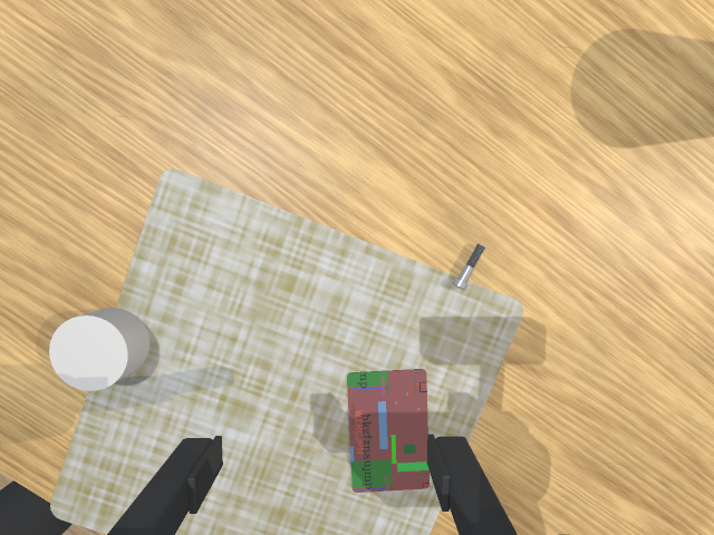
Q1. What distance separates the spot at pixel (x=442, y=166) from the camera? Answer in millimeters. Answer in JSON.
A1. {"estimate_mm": 231}

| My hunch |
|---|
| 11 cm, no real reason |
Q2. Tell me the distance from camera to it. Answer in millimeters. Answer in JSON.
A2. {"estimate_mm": 231}

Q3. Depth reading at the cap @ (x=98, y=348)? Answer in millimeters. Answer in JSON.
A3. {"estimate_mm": 212}

